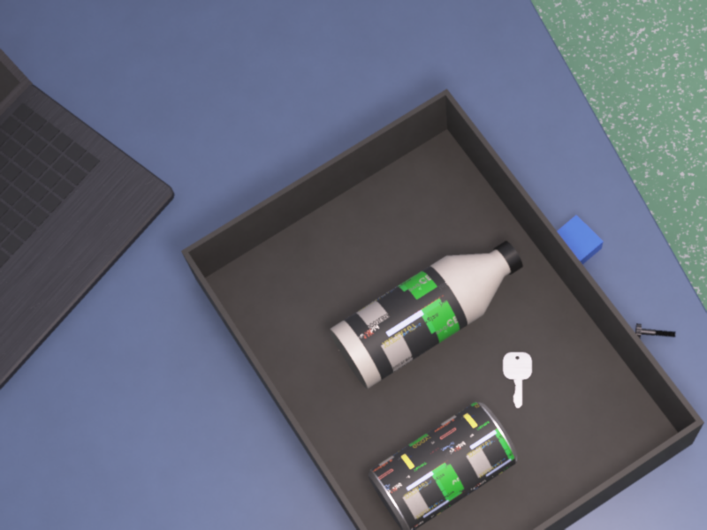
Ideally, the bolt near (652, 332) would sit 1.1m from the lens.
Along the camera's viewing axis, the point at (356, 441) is 1.3m out.
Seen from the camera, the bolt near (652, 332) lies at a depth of 1.3m.
